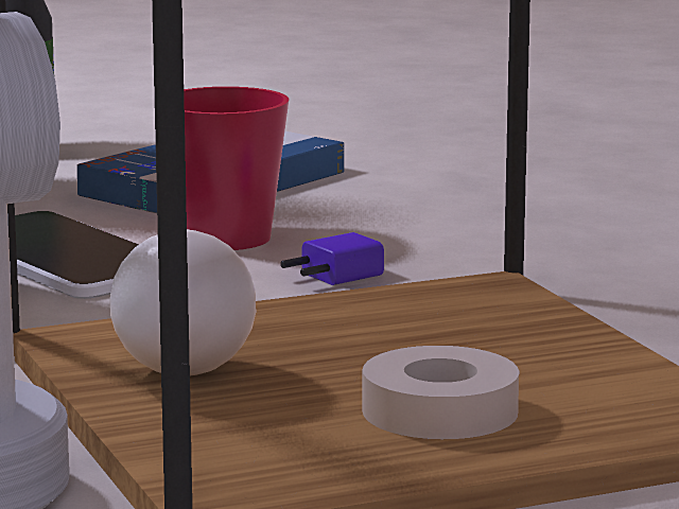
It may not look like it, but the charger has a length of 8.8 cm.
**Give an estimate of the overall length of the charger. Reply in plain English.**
That's given as 8.8 cm.

